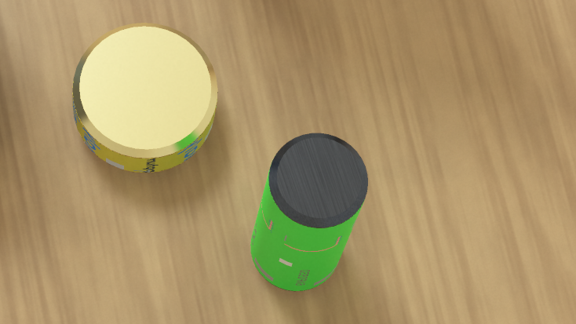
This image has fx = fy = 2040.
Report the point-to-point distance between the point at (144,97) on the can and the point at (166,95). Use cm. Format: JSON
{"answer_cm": 1.3}
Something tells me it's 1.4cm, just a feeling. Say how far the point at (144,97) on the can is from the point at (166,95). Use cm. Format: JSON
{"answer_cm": 1.3}
